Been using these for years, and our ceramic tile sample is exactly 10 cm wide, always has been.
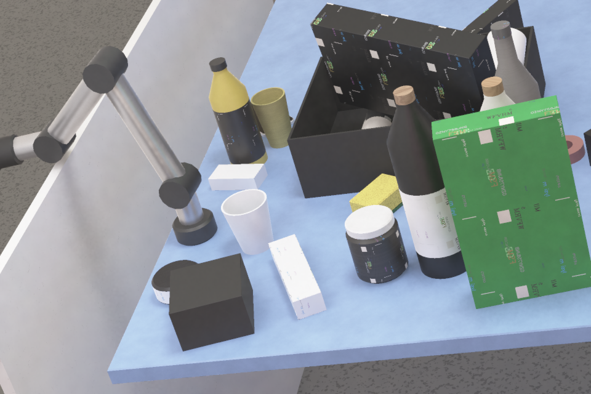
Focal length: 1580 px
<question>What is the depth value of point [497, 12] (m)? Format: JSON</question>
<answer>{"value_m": 2.99}</answer>
